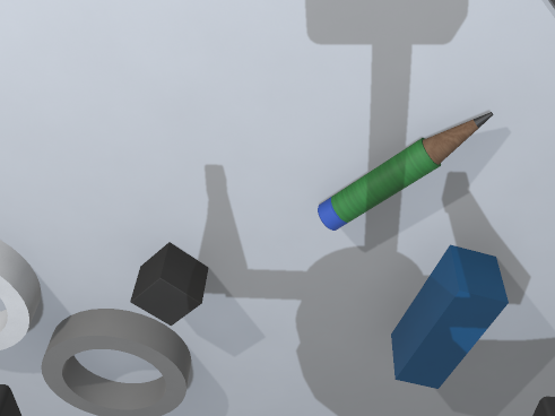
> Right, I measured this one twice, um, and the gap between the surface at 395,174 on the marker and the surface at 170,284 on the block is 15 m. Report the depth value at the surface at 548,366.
47.5 cm
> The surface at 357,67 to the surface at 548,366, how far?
28.5 cm
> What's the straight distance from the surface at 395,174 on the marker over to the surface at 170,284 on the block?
About 14.8 cm, going by the photo. Is 15 m a typo?
